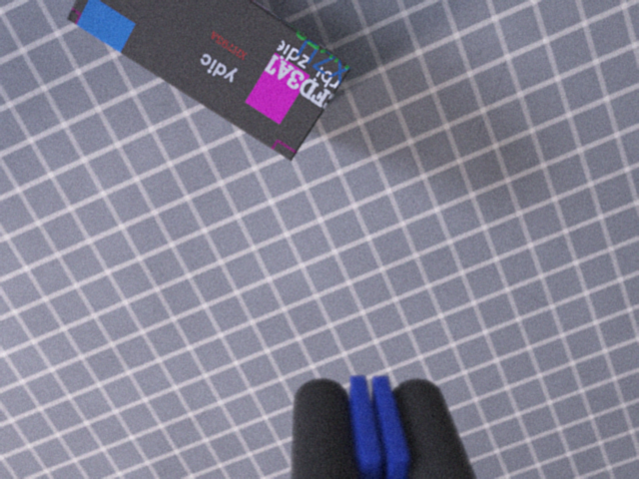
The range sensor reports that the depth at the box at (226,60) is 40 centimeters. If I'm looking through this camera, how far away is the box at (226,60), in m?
0.4 m
